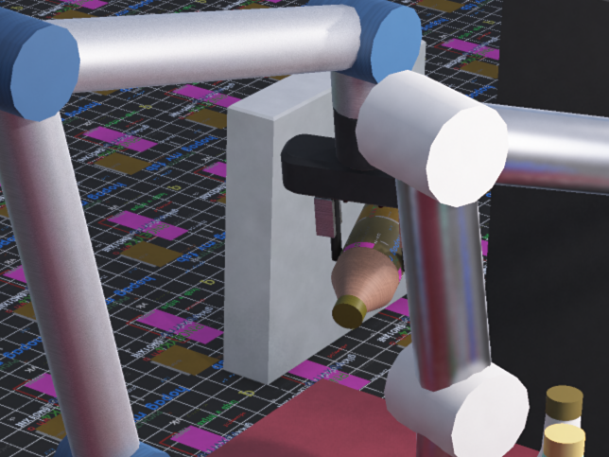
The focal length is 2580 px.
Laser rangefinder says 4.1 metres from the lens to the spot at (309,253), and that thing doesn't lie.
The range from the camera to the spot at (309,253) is 4.1 metres.
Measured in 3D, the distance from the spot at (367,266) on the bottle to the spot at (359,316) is 0.05 metres.
